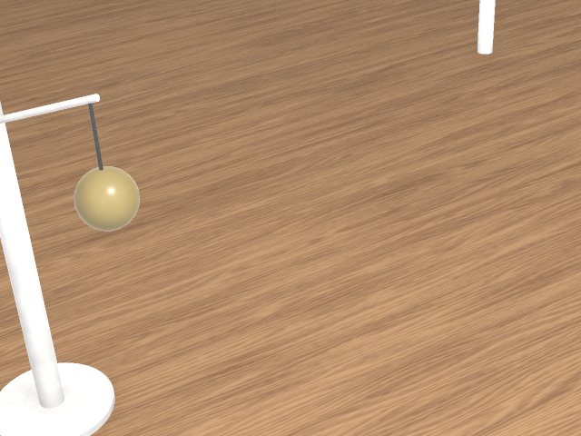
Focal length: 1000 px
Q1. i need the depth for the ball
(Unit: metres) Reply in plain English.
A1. The camera is separated from the ball by 0.844 m.

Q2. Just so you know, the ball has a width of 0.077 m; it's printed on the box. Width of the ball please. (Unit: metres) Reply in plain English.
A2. Edge to edge, the ball spans 0.077 m.

